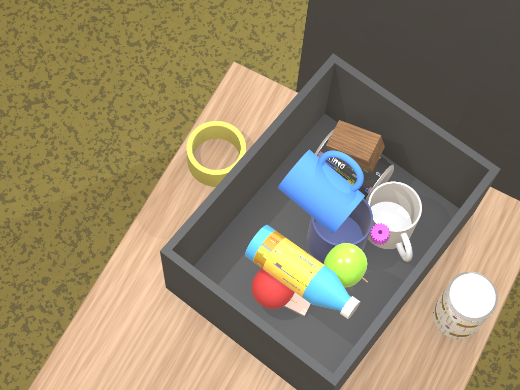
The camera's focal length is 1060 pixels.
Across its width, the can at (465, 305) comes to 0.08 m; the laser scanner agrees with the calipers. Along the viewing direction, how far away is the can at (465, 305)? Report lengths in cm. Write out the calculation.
Actual span ≈ 8.0 cm (your figure)
Endpoints: (444, 289), (485, 321)
Span in the image = sqrt((485 - 444)^2 + (321 - 289)^2) = 52 px
Depth = focal length * actual span / span in the image = 1060 * 8.0 / 52 = 163.1 cm
